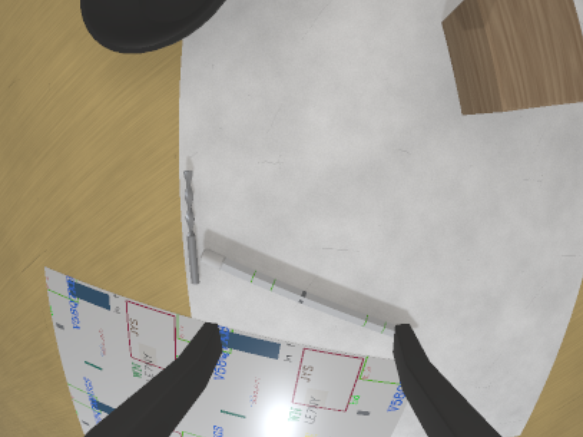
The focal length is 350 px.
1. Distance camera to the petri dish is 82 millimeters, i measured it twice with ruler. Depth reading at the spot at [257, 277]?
197 millimeters
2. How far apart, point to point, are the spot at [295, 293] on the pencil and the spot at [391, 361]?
83 millimeters
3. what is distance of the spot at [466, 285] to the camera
190 millimeters
